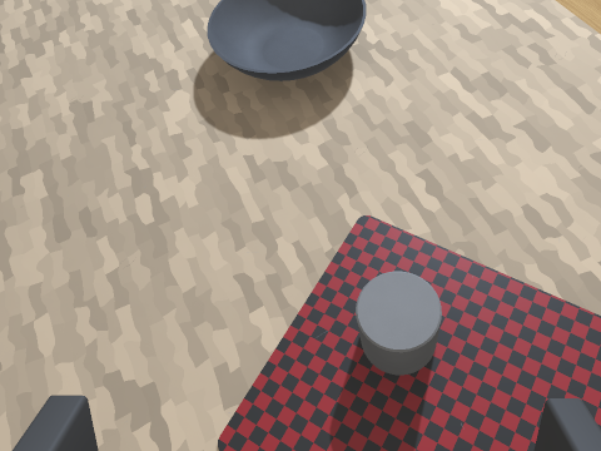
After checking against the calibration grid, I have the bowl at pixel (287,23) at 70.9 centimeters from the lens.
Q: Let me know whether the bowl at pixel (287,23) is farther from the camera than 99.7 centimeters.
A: no
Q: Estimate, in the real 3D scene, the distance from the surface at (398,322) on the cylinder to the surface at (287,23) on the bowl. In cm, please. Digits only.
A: 48.5
